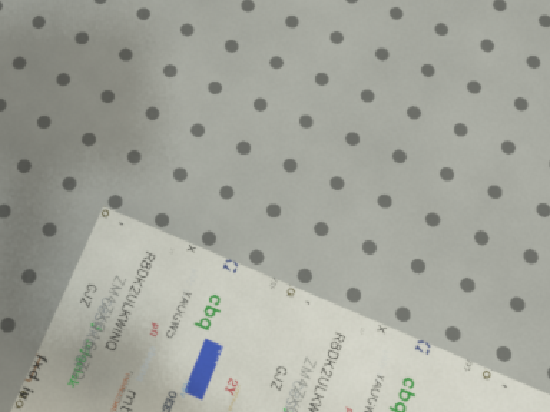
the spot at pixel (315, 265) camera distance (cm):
21.3
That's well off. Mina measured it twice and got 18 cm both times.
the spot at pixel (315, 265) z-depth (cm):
18
